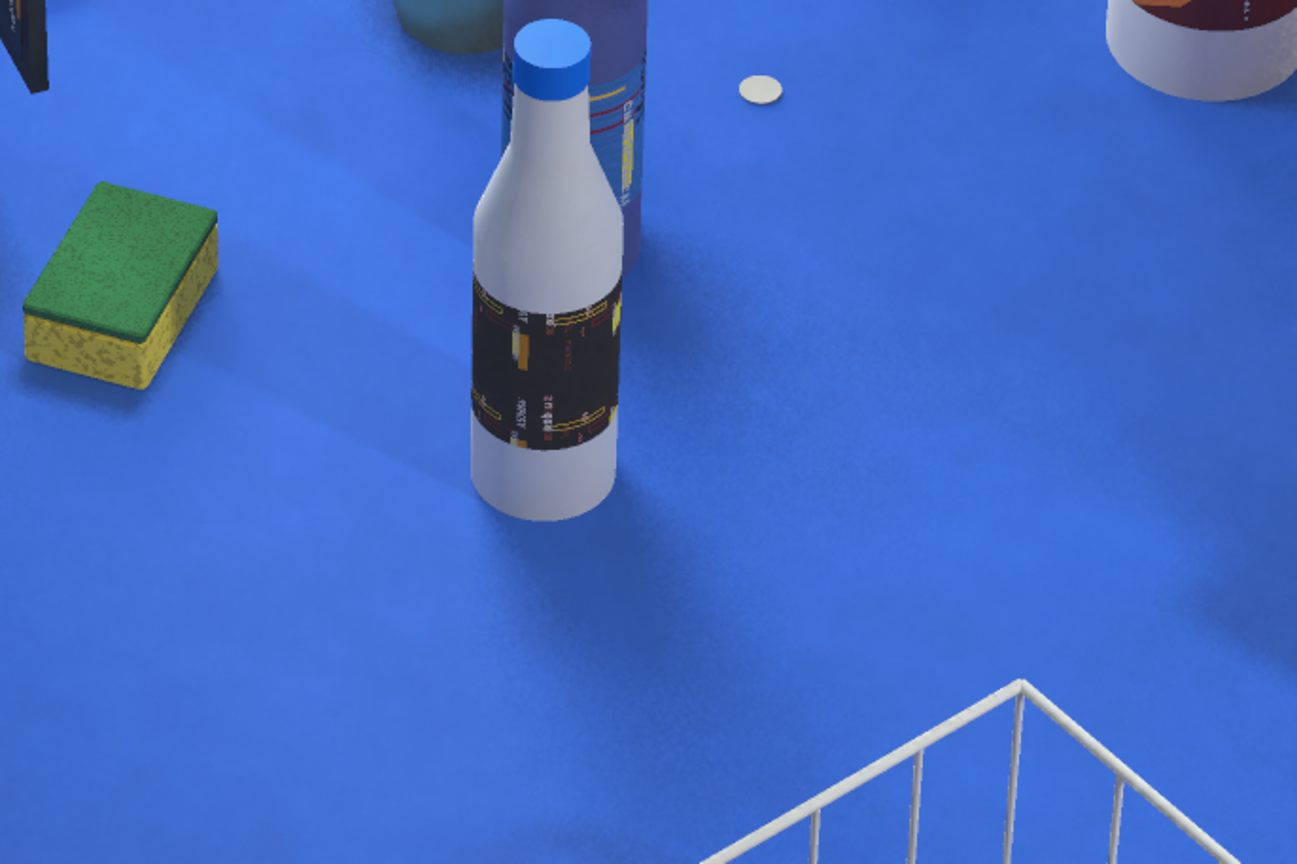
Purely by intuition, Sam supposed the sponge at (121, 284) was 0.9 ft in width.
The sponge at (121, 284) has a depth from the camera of 9.8 ft.
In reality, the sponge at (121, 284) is 0.2 ft wide.
